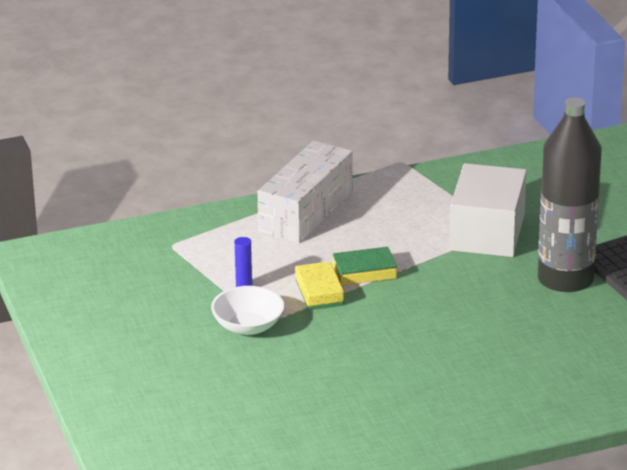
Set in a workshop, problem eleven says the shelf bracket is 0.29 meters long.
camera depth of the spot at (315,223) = 3.91 meters.
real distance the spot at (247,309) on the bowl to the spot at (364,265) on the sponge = 0.2 meters.
